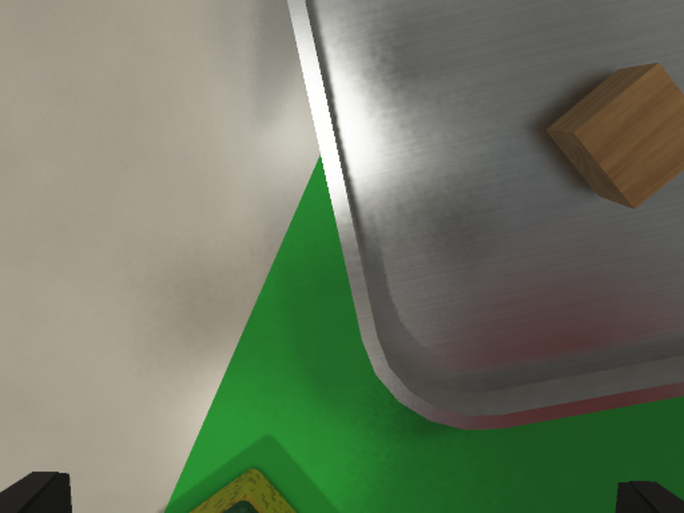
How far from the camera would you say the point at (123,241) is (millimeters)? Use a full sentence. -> The camera is separated from the point at (123,241) by 211 millimeters.
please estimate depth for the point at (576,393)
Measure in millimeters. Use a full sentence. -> The distance from the camera to the point at (576,393) is 201 millimeters.
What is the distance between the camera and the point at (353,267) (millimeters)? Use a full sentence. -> Relative to the camera, the point at (353,267) sits at a depth of 189 millimeters.
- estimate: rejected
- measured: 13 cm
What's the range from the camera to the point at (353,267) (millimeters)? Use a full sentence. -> The range from the camera to the point at (353,267) is 130 millimeters.
